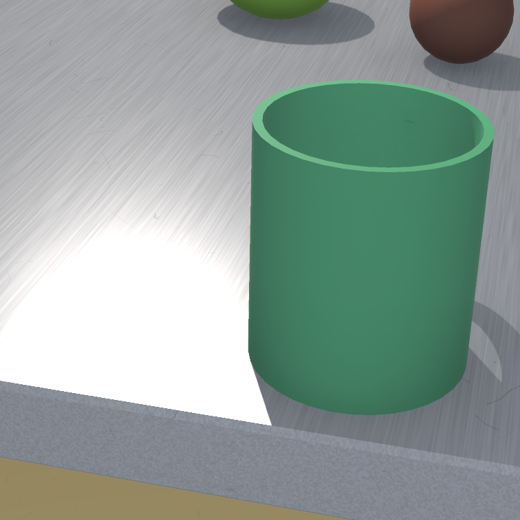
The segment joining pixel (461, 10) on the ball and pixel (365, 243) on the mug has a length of 12.2 inches.
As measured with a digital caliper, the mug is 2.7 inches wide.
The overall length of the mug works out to 4.2 inches.
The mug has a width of 2.7 inches.
